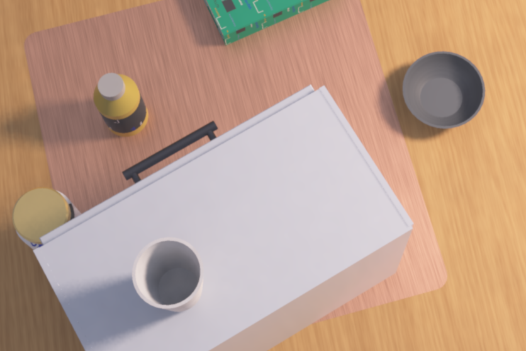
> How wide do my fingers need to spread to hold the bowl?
Probably around 0.1 metres.
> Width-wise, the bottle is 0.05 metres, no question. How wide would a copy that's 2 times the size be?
It works out to 0.1 metres.
